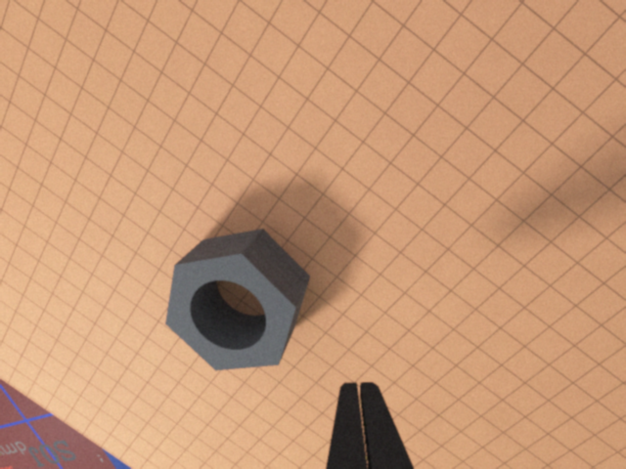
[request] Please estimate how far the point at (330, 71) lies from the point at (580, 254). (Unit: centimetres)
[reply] 9cm
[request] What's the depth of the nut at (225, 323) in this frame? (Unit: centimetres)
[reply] 15cm
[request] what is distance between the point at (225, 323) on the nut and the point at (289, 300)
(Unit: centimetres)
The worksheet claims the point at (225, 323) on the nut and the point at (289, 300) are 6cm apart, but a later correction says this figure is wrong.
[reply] 3cm
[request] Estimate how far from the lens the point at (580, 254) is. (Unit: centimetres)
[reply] 13cm
